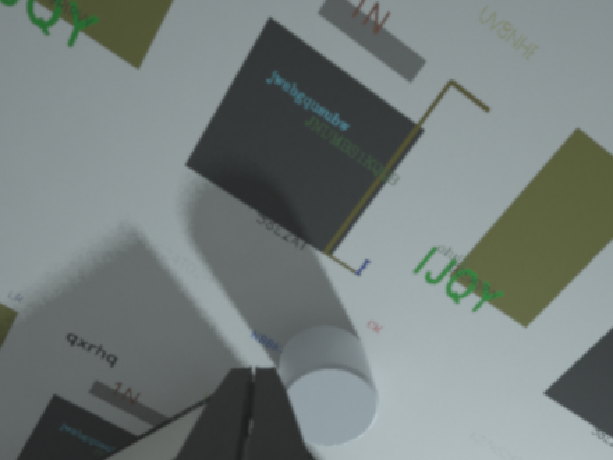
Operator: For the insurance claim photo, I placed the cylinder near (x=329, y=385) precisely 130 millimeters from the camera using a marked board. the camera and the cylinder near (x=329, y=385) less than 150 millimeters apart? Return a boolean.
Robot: true
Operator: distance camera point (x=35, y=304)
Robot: approximately 146 millimeters
